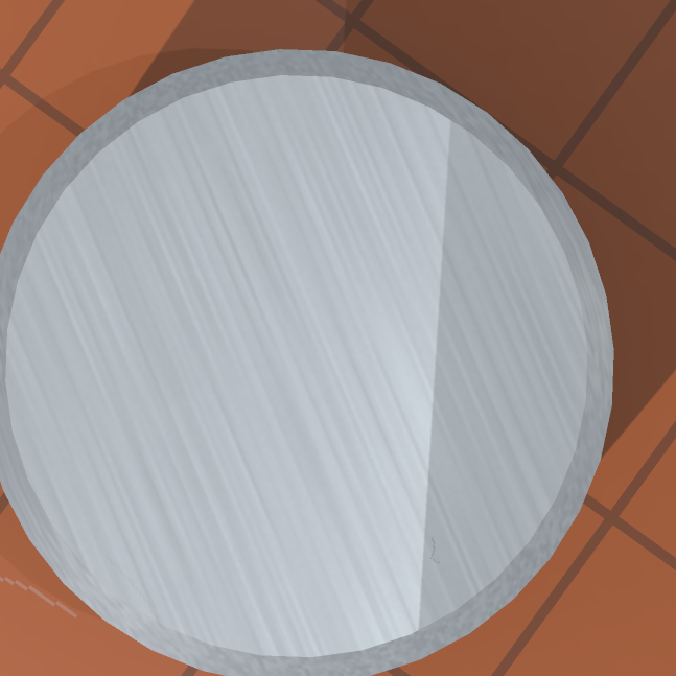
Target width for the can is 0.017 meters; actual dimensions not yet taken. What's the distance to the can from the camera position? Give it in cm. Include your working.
Actual span ≈ 8.4 cm
Edge pixels: (60, 154), (531, 578)
Apparent span = √((531 − 60)² + (578 − 154)²) = 634 px
Focal length ≈ 2540 px
Depth = focal length × actual span ÷ apparent span = 2540 × 8.4 ÷ 634 = 33.7 cm
